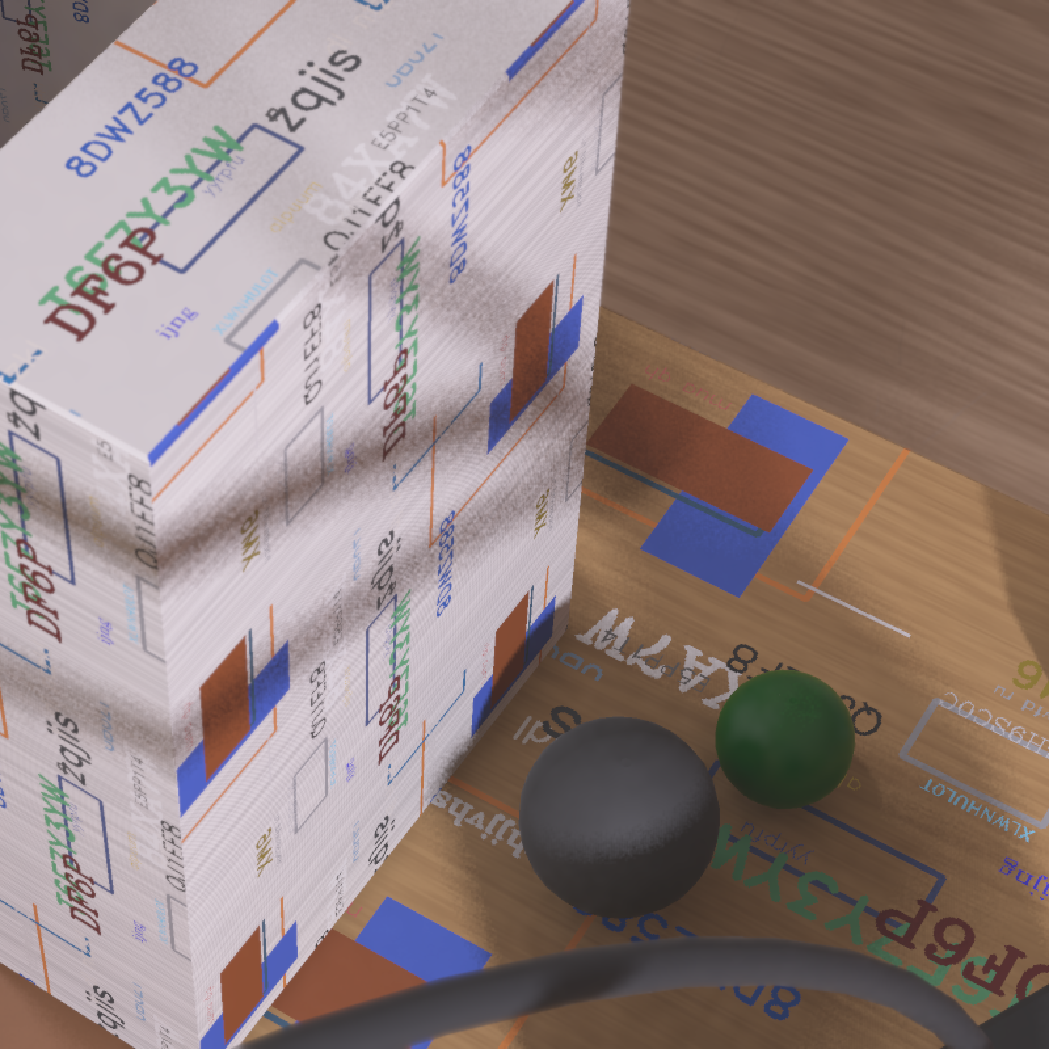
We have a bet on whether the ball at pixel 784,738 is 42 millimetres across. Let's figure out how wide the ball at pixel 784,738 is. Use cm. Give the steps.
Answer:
Distance from the camera ≈ 65.3 cm
Edges: (736, 690), (834, 788)
Size in pixels = √((834 - 736)² + (788 - 690)²) = 139 px
Focal length ≈ 3010 px
Real size = distance from the camera · size in pixels / focal length = 65.3 · 139 / 3010 = 3.0 cm
